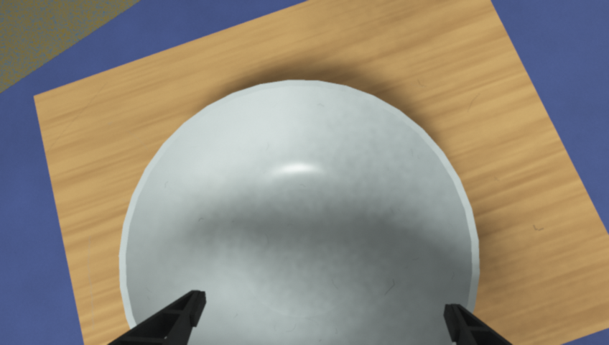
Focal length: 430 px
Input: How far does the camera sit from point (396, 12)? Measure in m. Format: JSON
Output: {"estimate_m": 0.254}
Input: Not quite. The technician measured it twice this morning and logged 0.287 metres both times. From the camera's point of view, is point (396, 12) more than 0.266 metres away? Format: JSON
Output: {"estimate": true}
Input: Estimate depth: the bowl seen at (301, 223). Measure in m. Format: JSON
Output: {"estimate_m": 0.257}
